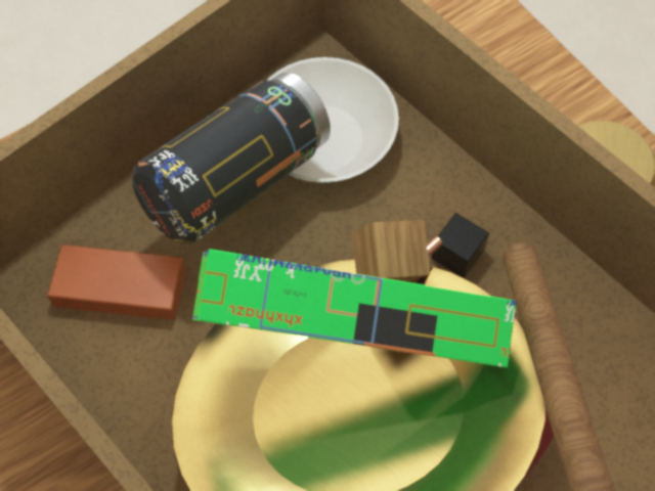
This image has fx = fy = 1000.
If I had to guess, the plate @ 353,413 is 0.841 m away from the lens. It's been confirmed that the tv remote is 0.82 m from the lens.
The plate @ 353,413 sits 0.681 m from the camera.
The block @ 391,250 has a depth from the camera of 0.696 m.
